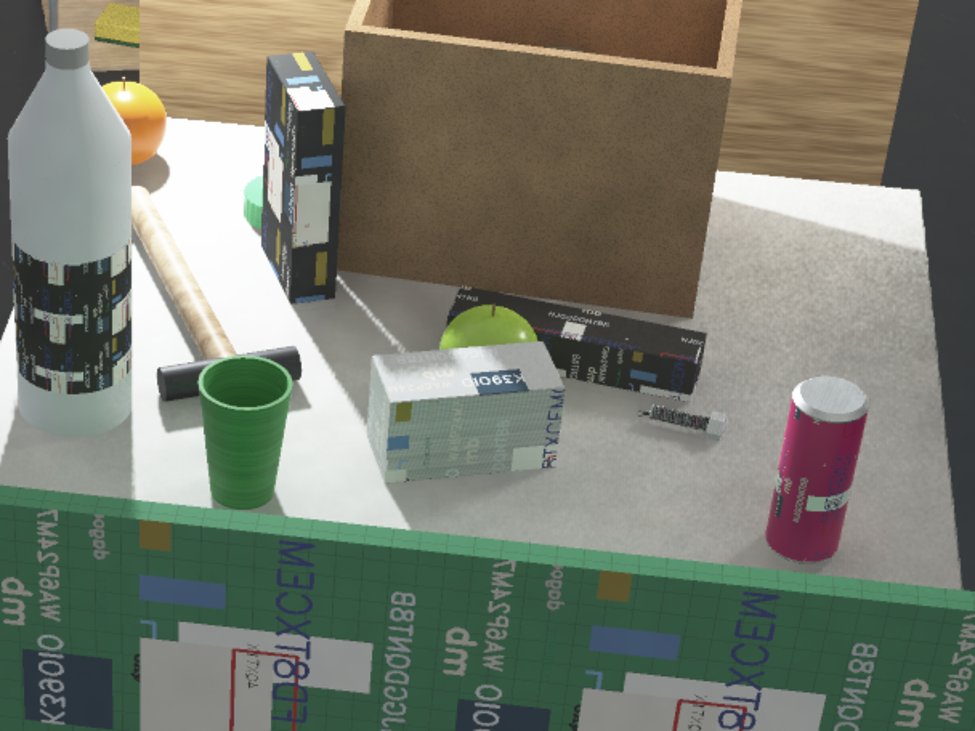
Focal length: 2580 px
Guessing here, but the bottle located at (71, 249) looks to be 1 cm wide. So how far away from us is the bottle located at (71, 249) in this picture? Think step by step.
True size ~ 8.5 cm
Endpoints: (12, 233), (131, 232)
Apparent size = sqrt((131 - 12)**2 + (233 - 232)**2) = 119 px
Distance = focal length * true size / apparent size = 2580 * 8.5 / 119 = 184.3 cm
